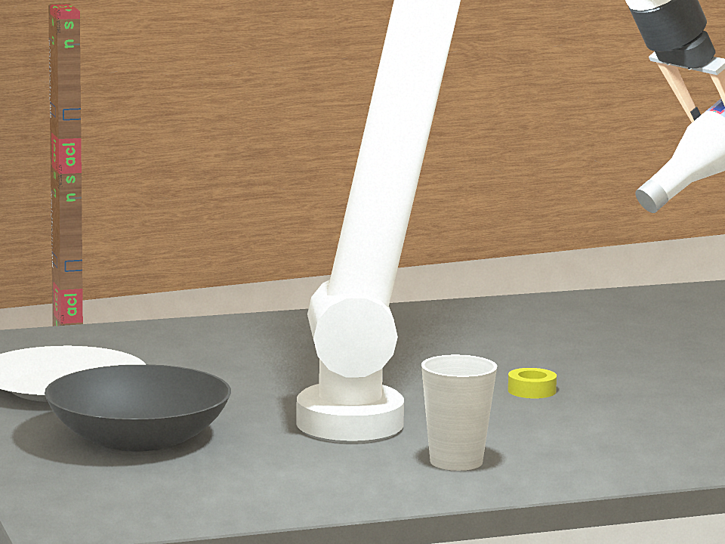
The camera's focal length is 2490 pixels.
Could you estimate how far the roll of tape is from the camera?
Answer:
around 2.73 m
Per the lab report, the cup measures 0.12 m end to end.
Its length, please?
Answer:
0.12 m
